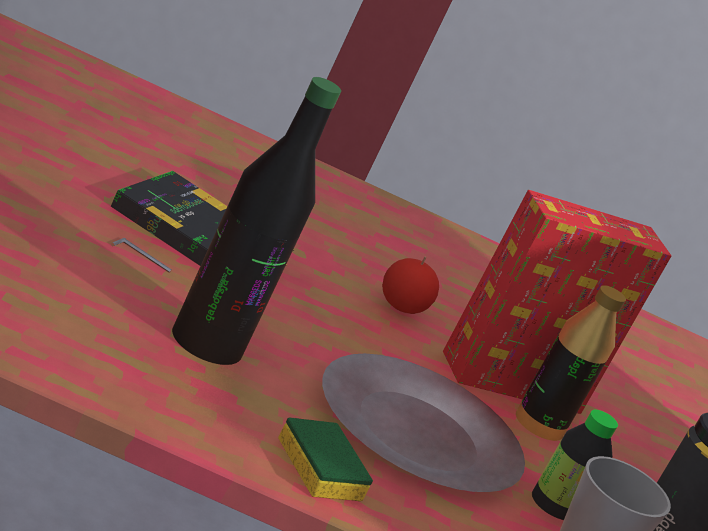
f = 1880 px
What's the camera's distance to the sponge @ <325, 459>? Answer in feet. 5.7 feet
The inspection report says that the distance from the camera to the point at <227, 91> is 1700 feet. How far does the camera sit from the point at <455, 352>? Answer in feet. 6.8 feet
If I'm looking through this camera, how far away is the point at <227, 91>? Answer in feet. I think there's been a mix-up: it looks like 14.5 feet, not 1700 feet.
